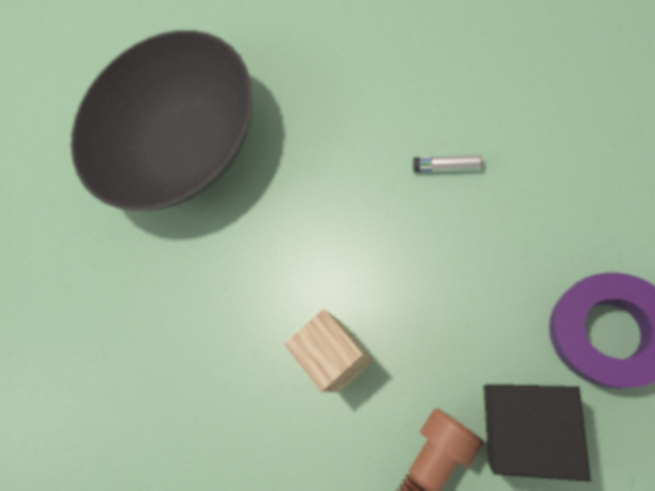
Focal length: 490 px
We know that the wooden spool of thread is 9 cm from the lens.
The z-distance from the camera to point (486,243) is 32 cm.
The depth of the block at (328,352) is 28 cm.
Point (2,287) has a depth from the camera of 40 cm.
